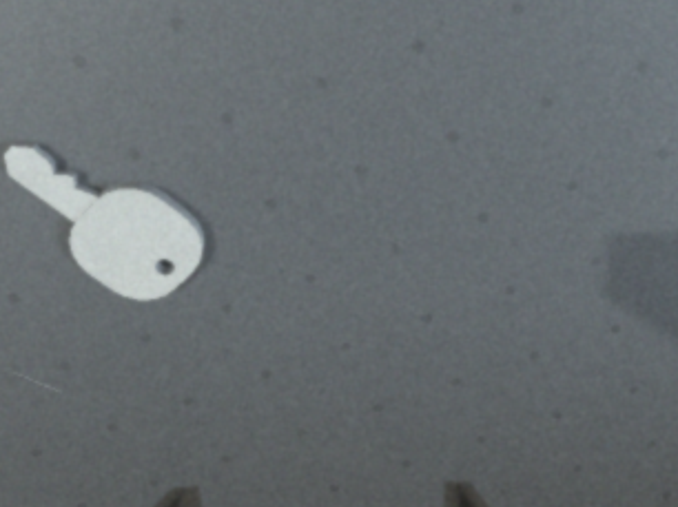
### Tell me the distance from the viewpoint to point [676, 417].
21.7 cm

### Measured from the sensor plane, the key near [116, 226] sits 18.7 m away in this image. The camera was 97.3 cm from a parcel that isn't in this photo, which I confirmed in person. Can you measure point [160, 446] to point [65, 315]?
4.2 cm

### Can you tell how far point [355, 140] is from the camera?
18.1 cm

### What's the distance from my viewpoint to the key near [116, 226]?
18.7 m can't be right. It looks like about 18.7 cm.

